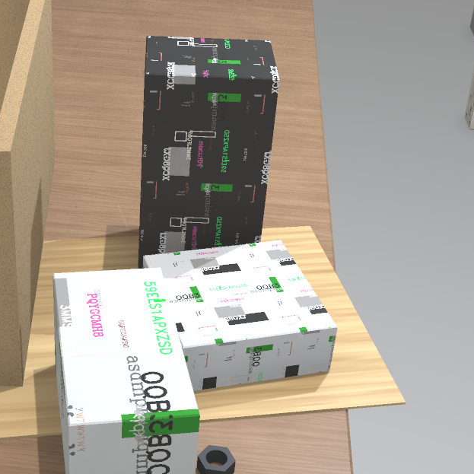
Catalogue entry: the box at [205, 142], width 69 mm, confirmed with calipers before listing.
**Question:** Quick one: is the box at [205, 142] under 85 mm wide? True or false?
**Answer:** true

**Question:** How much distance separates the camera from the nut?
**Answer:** about 441 mm

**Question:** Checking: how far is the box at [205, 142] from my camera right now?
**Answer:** about 513 mm

